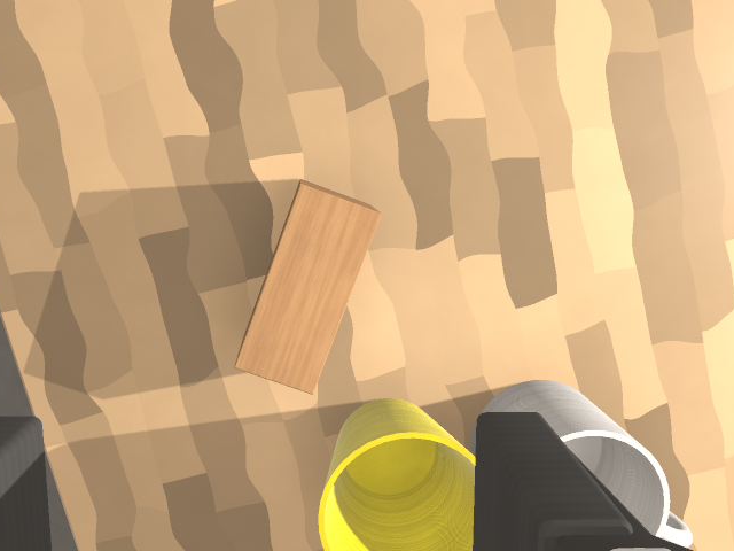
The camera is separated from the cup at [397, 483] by 45.3 cm.
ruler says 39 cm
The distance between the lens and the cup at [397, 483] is 39 cm.
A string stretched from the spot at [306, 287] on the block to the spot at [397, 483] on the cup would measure 13.4 cm.
